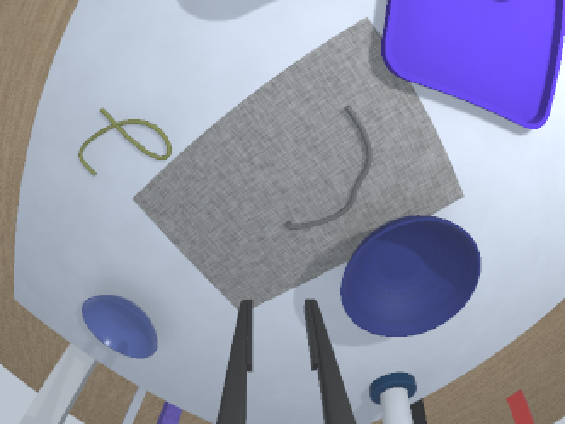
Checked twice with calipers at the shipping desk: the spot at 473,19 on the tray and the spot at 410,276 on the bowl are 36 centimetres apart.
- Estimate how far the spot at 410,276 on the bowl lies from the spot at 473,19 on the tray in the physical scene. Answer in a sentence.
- That's given as 36 centimetres.
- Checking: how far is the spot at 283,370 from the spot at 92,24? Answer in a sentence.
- I get 67 centimetres.
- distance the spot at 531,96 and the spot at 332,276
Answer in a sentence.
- It comes to 39 centimetres.
